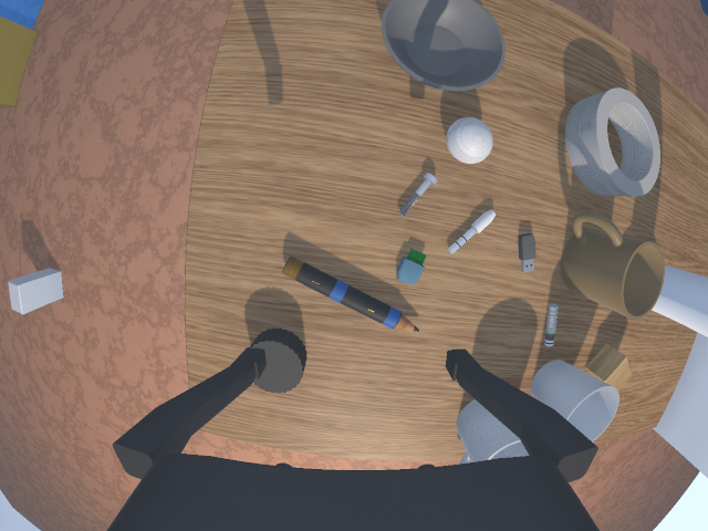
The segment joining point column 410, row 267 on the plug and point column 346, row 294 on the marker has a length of 5.7 cm.
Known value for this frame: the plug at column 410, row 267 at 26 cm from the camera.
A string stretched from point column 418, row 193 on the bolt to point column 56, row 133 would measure 149.9 cm.
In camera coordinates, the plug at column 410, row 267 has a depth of 26 cm.
